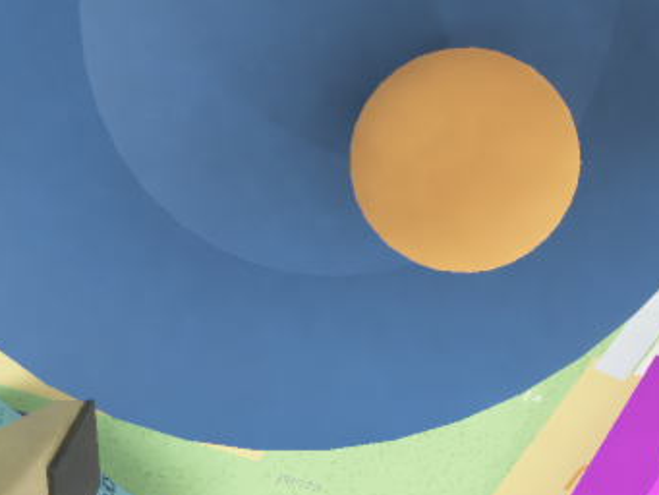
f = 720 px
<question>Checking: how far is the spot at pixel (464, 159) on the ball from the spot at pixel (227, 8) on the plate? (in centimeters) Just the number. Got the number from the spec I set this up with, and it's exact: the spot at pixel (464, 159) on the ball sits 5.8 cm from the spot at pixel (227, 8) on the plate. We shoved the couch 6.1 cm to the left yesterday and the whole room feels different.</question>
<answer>5.8</answer>
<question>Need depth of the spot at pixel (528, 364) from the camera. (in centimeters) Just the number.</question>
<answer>19.3</answer>
